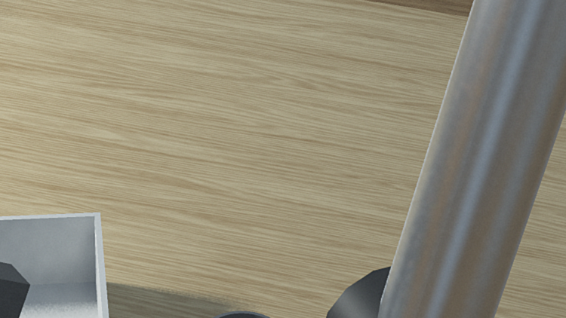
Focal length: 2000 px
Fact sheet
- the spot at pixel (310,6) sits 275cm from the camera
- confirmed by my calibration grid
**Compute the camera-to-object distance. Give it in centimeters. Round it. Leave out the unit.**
275

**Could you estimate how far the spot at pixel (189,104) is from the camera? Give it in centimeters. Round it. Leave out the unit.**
253

